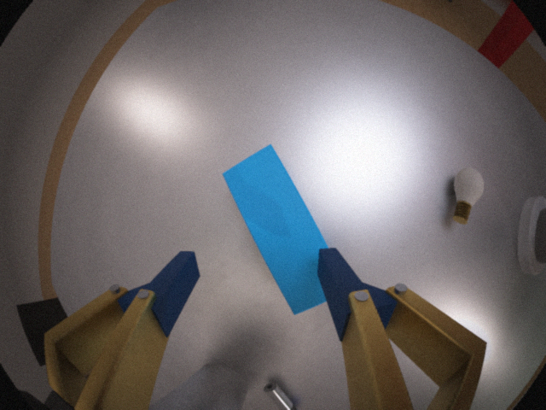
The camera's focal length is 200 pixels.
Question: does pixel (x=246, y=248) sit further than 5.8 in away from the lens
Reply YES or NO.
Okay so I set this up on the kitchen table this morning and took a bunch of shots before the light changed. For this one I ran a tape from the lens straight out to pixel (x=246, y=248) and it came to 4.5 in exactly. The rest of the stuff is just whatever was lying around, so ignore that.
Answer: NO

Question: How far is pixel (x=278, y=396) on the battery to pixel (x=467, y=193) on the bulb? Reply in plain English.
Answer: I get 7 in.

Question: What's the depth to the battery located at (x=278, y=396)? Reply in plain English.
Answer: Depth: 3.6 in.

